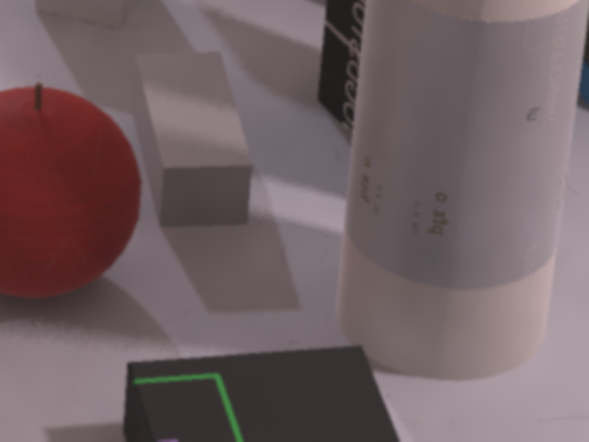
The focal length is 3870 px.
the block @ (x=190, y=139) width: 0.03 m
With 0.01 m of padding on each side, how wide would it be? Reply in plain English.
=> Going by the figure you gave, it's 0.05 m.
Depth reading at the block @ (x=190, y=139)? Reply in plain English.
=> 1.13 m from the camera.
